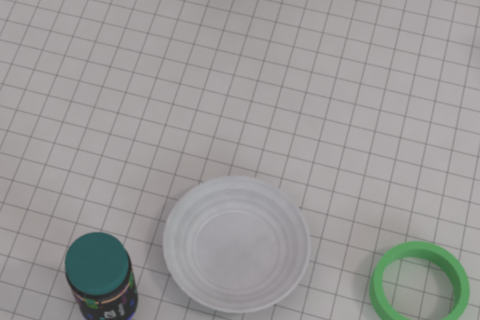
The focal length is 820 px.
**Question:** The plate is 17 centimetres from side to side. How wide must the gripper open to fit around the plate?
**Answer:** 17 centimetres.

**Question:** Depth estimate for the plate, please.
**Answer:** About 97.5 centimetres.

